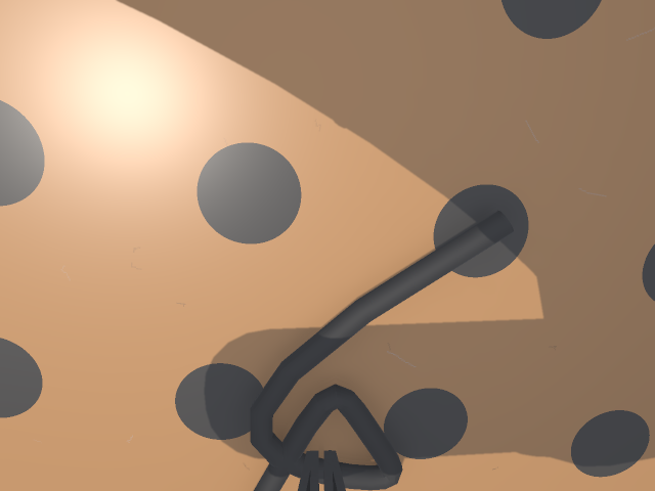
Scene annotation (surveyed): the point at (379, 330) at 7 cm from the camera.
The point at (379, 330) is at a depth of 7 cm.
